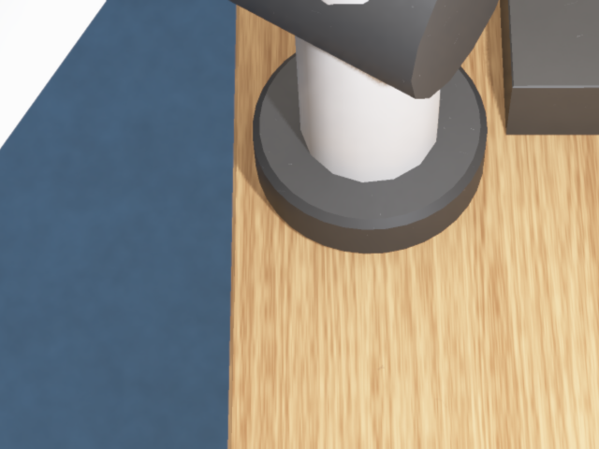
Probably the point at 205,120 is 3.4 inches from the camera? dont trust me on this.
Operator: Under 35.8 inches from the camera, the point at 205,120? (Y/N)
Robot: N
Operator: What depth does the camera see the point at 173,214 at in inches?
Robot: ~78.2 inches
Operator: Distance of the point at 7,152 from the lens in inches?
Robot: ~80 inches
